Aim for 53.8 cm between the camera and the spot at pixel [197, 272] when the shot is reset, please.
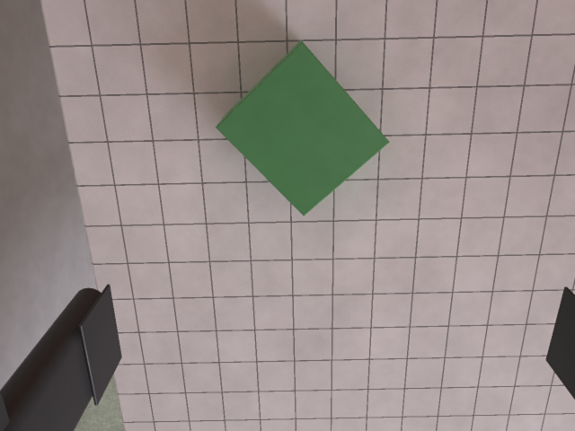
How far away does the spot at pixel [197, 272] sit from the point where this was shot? roughly 39 cm
